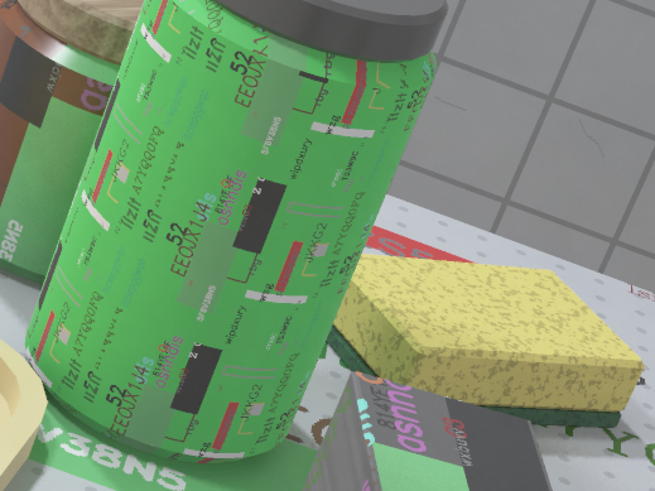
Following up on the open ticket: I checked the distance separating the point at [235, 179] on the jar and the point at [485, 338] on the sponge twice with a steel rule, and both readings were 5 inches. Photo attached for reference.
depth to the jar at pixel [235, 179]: 23 inches.
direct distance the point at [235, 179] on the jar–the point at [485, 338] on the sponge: 5 inches.
